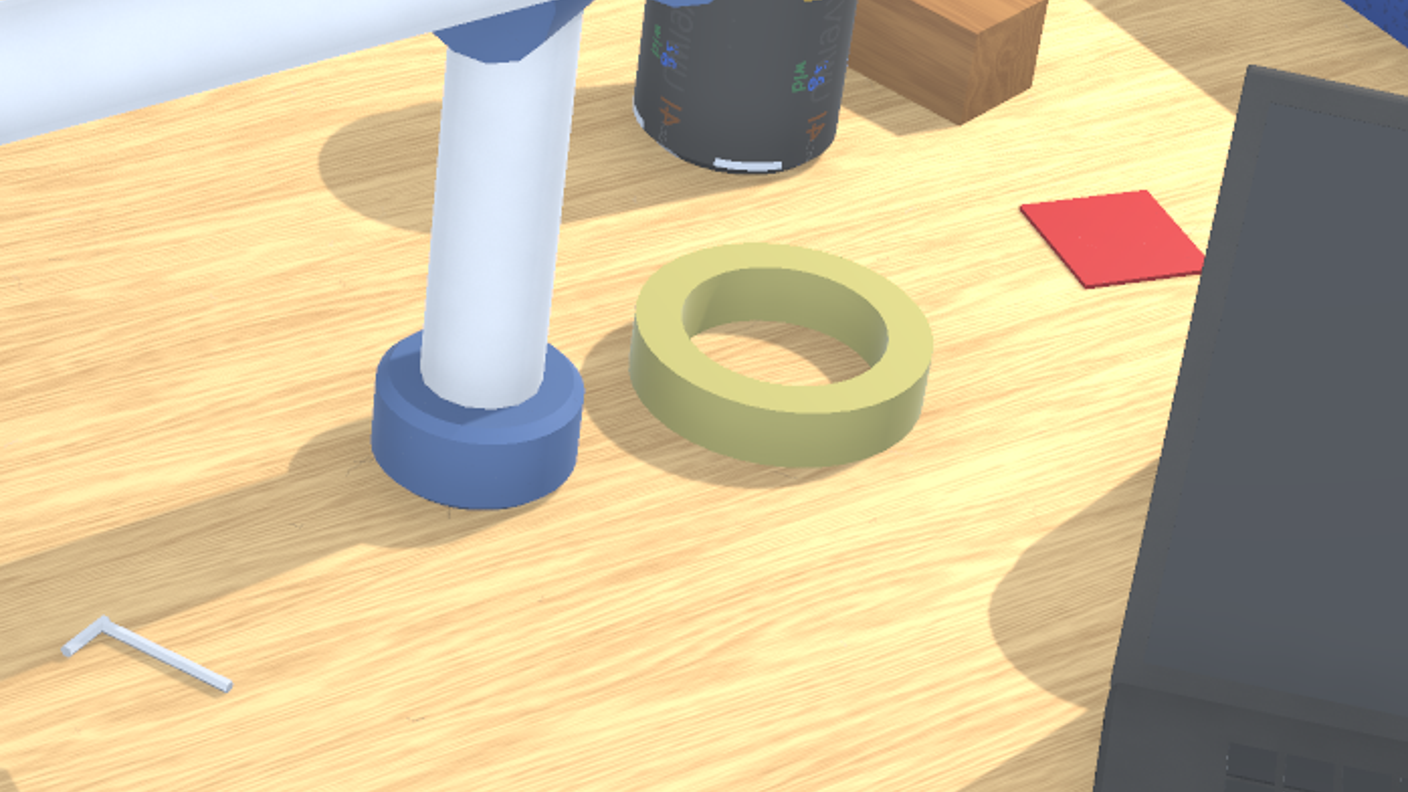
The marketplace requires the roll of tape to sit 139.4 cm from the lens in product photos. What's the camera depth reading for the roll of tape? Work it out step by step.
True size ~ 10.7 cm
Opposite edges: (633, 330), (926, 379)
Size in pixels = sqrt((926 - 633)**2 + (379 - 330)**2) = 297 px
Focal length ~ 3560 px
Distance from the camera = focal length * true size / size in pixels = 3560 * 10.7 / 297 = 128.3 cm
